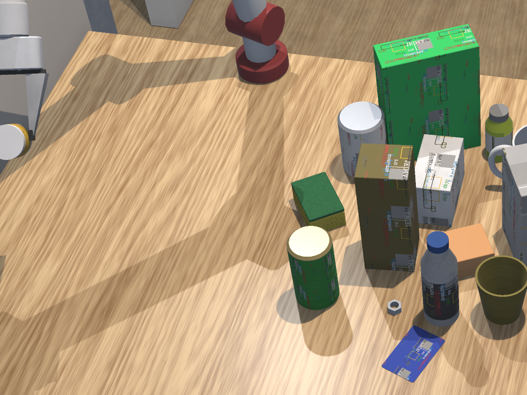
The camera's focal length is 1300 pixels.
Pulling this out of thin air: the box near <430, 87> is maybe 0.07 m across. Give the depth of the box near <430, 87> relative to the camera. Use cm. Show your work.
Physical span ≈ 16.0 cm
Edge pixels: (378, 105), (479, 83)
Span in the image = √((479 - 378)² + (105 - 83)²) = 103 px
Distance from the camera = focal length × physical span / span in the image = 1300 × 16.0 / 103 = 201.9 cm
